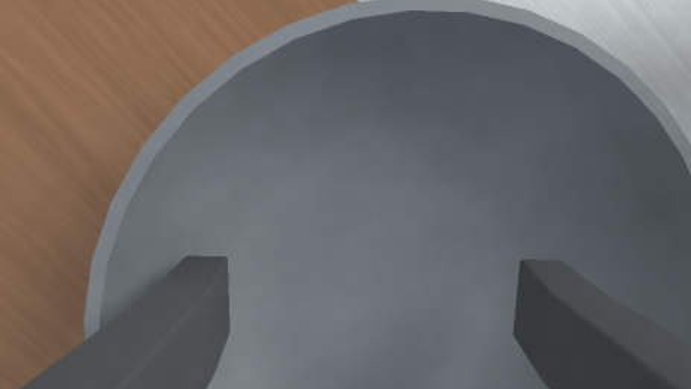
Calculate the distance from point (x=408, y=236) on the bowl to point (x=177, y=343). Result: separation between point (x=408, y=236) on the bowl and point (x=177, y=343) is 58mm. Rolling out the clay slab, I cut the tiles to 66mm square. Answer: 58mm.
